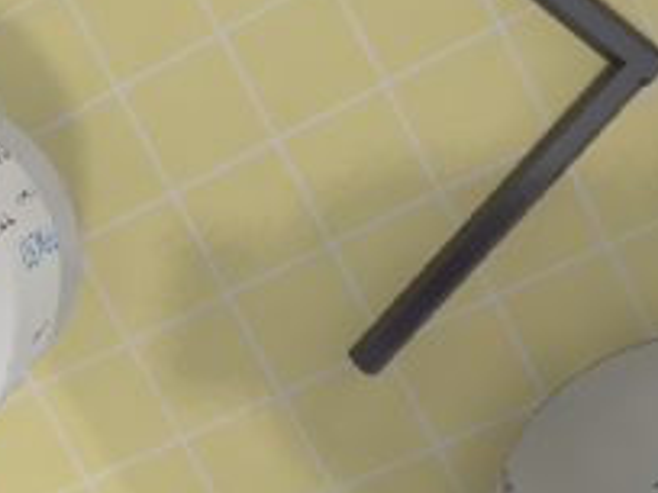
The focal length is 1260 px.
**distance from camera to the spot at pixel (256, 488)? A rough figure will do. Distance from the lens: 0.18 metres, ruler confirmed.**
0.18 metres

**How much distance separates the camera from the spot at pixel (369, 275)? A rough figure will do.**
~0.17 metres

